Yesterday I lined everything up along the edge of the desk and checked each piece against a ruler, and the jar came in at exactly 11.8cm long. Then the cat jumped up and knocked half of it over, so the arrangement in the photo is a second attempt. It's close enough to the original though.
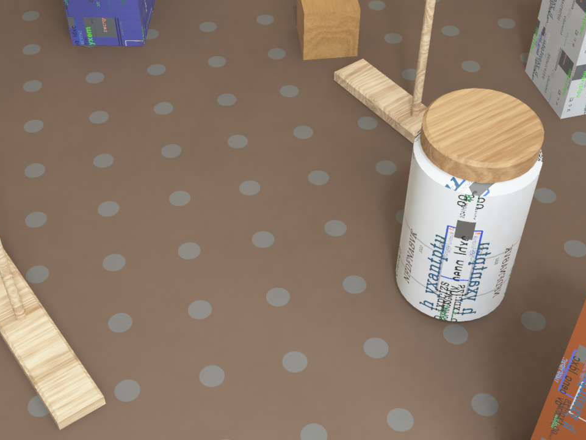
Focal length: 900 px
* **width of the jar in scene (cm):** 5.5
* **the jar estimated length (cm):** 11.8
